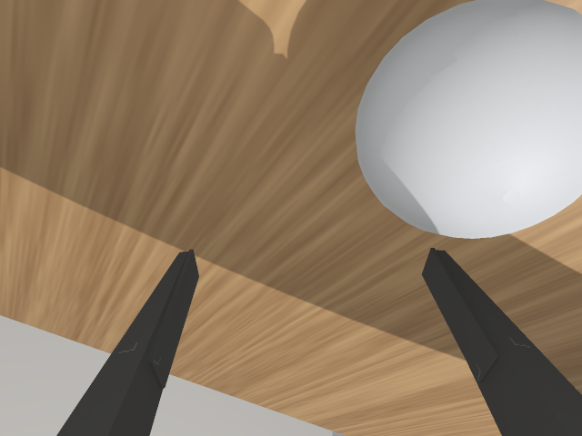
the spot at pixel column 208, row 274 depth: 18.6 cm
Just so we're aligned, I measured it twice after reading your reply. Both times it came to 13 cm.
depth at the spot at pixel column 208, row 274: 13 cm
